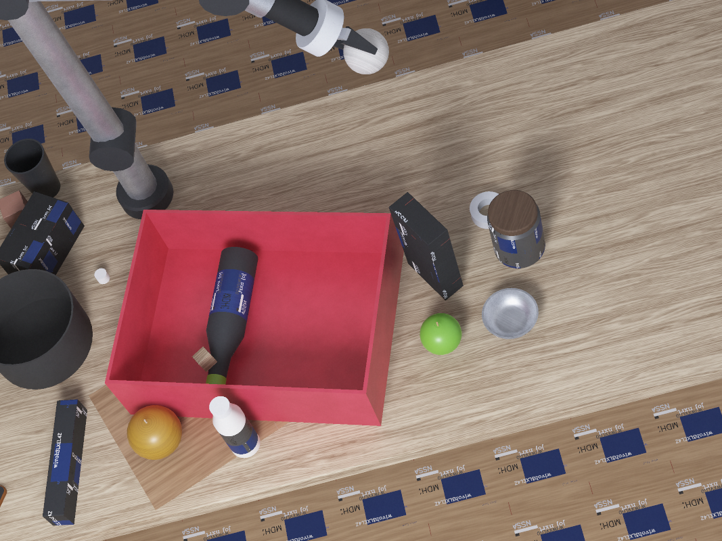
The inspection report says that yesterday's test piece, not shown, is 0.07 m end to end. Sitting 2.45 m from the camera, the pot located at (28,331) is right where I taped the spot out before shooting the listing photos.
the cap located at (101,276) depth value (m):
2.46
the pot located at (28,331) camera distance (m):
2.45
